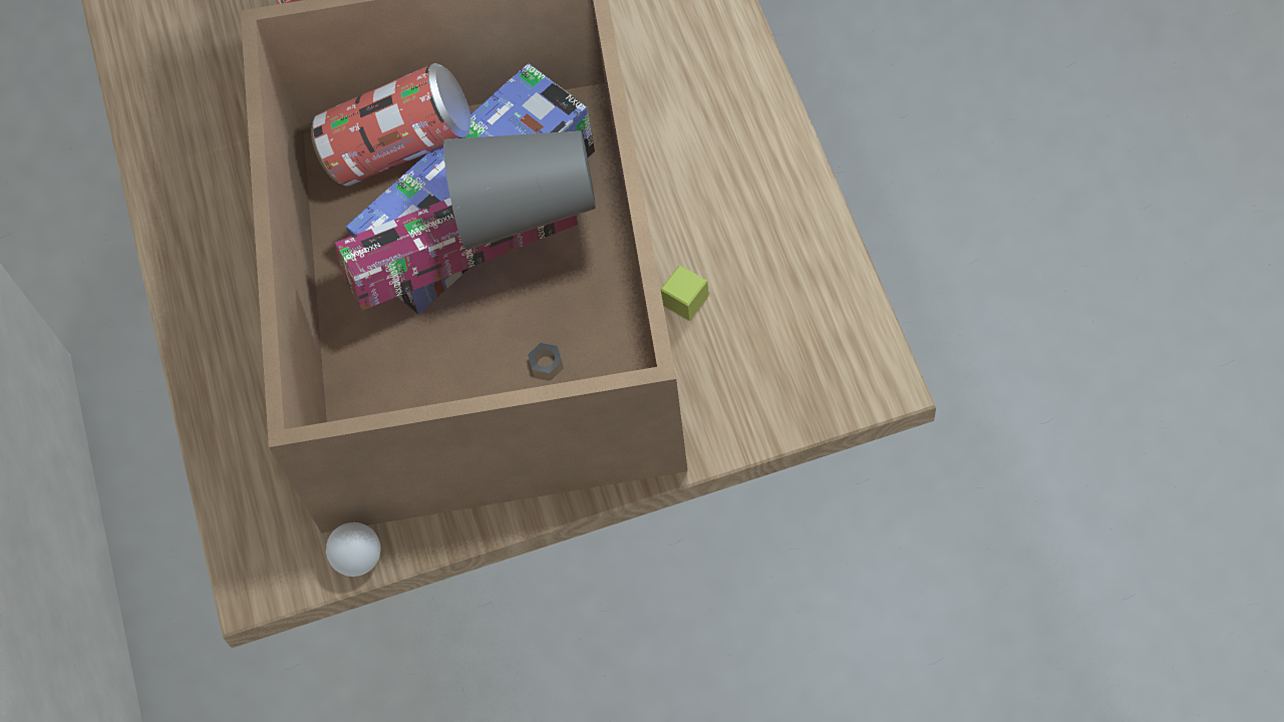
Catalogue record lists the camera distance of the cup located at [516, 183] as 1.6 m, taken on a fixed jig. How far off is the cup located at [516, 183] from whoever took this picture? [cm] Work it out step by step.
Depth = 160.0 cm (from the question)
There's nothing to calculate: the depth is 160.0 cm.
